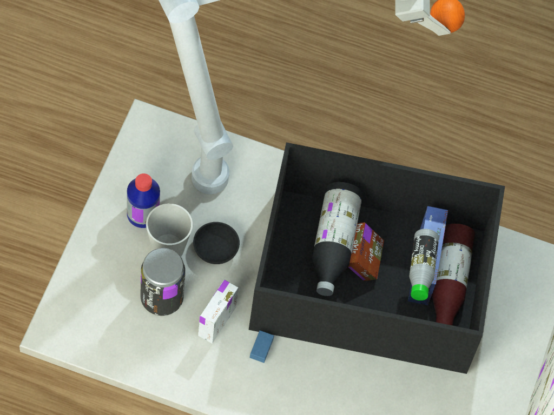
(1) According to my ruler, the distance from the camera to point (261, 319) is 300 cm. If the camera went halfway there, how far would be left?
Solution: 150 cm
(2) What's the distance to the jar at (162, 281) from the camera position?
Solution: 294 cm
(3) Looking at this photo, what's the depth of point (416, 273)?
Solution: 296 cm
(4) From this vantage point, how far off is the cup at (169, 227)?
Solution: 309 cm
